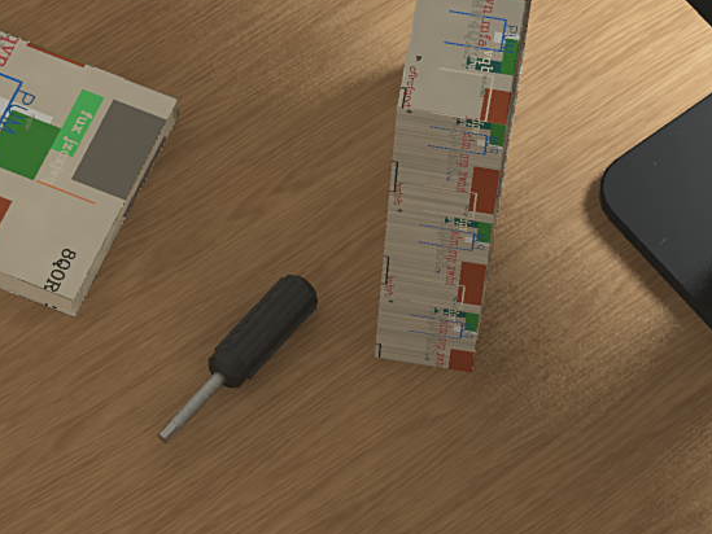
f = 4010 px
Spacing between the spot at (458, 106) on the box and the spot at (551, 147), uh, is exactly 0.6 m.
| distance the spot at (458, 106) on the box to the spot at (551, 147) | 0.6 m |
